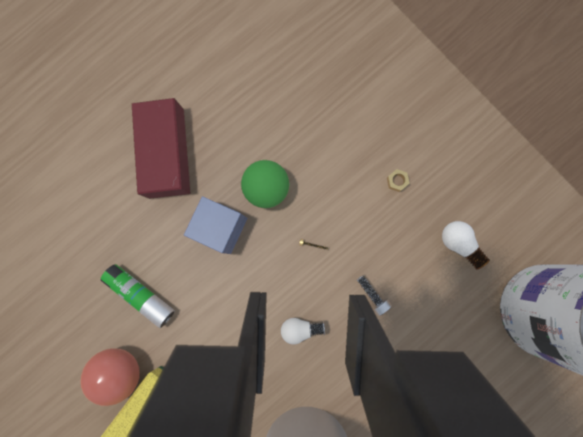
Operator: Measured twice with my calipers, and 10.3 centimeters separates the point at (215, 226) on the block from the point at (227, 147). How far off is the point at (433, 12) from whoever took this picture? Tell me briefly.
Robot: The depth is 129.6 centimeters.
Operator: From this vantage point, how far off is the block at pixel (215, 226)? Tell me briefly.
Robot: 41.4 centimeters from the camera.
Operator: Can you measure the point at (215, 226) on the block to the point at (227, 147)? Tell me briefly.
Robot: Straight line: 10.3 centimeters.
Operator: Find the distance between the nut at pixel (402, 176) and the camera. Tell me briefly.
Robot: That's 44.5 centimeters.
